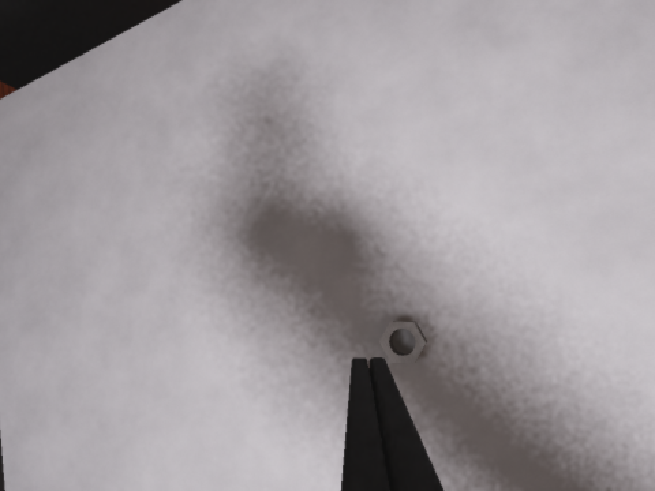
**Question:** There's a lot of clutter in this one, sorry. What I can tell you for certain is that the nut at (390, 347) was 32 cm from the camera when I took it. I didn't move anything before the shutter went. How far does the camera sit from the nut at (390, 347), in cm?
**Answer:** You said it's 32 centimeters.

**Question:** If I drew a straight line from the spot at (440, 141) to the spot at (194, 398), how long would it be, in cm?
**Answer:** Straight line: 32.7 centimeters.

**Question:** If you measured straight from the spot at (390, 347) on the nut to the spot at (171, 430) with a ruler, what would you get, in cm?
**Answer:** It comes to 22.9 centimeters.

